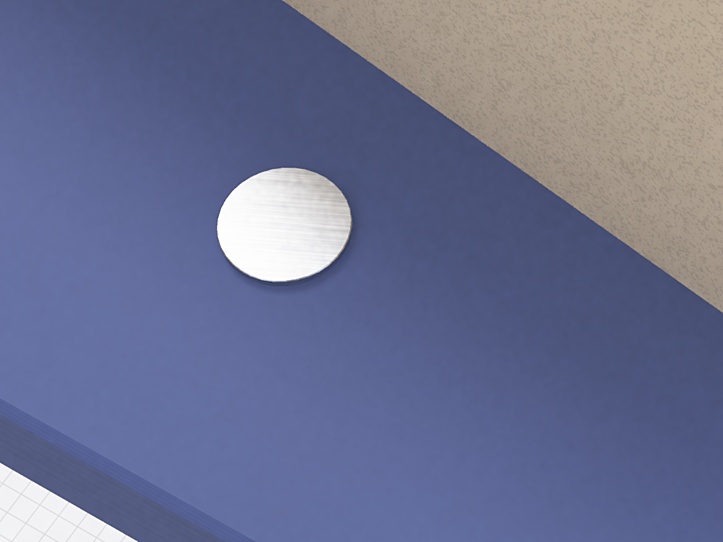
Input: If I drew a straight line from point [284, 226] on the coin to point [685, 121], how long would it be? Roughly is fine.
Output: about 4 in
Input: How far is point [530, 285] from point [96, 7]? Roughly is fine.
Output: about 4 in
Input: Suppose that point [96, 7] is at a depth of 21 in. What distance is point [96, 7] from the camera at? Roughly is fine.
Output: 21 in
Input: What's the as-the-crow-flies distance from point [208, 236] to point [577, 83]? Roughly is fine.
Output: about 3 in
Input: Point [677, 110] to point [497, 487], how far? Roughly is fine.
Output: about 3 in
